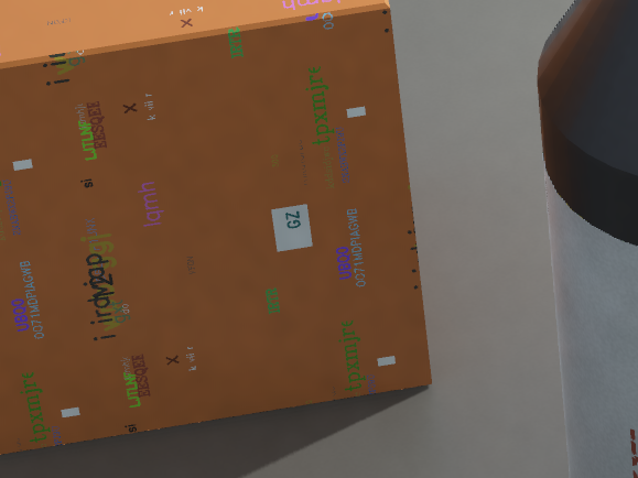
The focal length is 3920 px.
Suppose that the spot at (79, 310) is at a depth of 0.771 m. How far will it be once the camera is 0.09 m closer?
0.681 m
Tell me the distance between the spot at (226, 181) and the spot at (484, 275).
0.086 m
